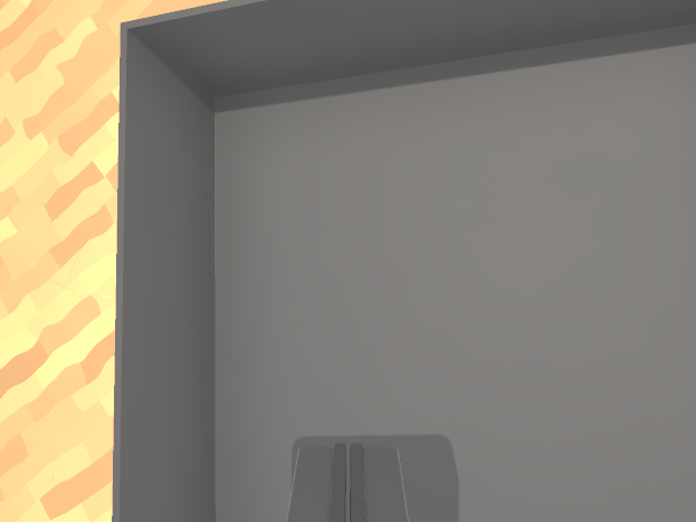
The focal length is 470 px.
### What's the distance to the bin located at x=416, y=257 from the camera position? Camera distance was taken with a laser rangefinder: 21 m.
21 m can't be right. It looks like about 20.6 cm.

